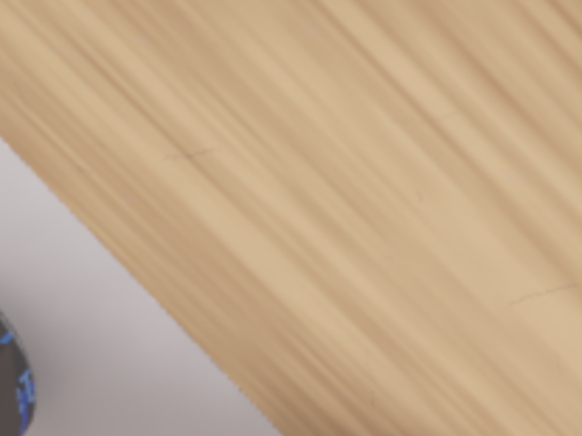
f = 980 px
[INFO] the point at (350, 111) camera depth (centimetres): 18.7
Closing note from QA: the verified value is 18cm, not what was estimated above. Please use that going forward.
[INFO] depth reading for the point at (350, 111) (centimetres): 18
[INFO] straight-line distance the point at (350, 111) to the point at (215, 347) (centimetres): 7.2
